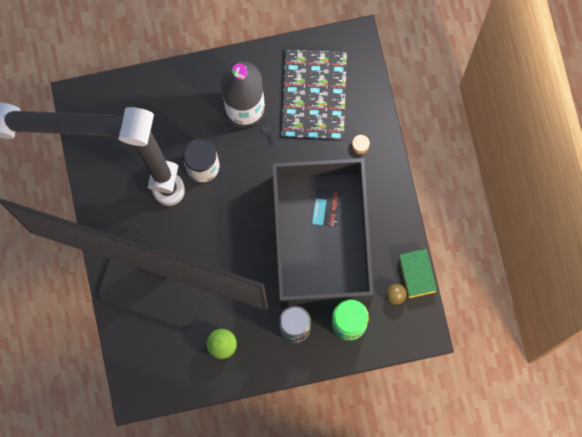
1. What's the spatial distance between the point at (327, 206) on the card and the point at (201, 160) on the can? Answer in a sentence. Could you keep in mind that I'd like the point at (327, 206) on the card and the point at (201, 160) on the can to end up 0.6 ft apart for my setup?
A string stretched from the point at (327, 206) on the card to the point at (201, 160) on the can would measure 1 ft.
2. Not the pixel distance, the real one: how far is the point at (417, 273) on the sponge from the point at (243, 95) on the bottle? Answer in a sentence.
The Euclidean distance from the point at (417, 273) on the sponge to the point at (243, 95) on the bottle measures 1.8 ft.
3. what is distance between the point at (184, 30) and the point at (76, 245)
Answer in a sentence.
The 3D distance between the point at (184, 30) and the point at (76, 245) comes to 4.4 ft.
